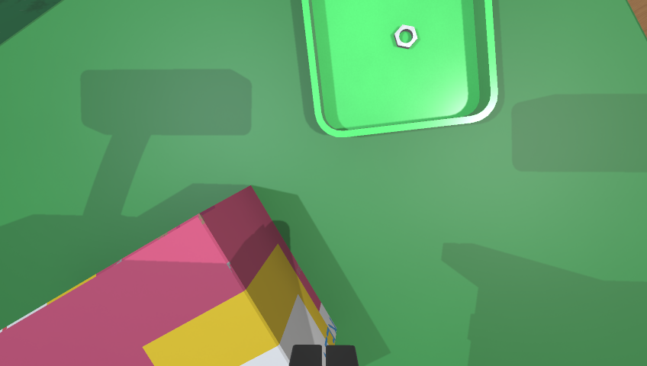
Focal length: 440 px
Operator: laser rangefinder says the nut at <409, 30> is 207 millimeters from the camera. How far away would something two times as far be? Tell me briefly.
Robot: That would be 414 millimeters.
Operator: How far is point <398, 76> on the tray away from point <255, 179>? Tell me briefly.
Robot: 90 millimeters
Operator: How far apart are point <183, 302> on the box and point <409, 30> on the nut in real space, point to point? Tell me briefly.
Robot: Straight line: 156 millimeters.
